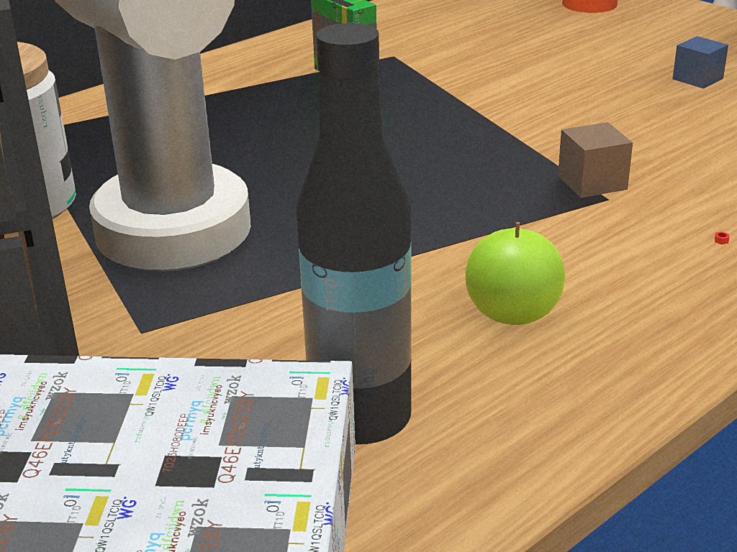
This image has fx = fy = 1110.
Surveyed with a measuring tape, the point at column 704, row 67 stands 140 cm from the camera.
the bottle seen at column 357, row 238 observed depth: 75 cm.
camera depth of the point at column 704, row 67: 140 cm.
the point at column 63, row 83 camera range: 174.4 cm.
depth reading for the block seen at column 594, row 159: 115.1 cm.
